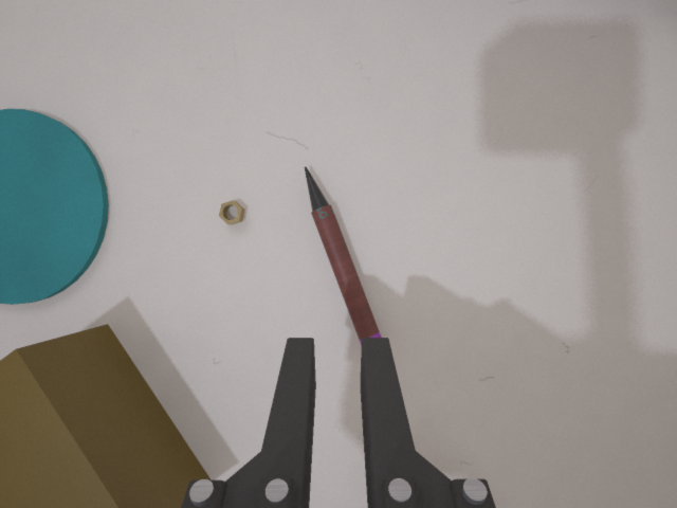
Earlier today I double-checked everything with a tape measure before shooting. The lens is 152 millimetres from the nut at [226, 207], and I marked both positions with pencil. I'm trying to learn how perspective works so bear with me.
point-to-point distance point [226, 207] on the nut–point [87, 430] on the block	84 millimetres.
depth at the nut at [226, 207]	152 millimetres.
